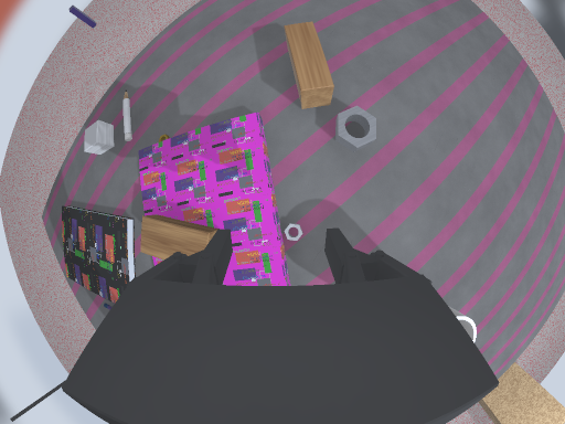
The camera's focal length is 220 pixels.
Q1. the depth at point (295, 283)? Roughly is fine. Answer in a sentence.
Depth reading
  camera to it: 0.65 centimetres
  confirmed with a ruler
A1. That 0.65 centimetres doesn't fit this picture. I'd estimate 23 centimetres.

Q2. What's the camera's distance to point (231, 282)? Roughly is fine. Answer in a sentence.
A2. It's roughly 22 centimetres from the lens.

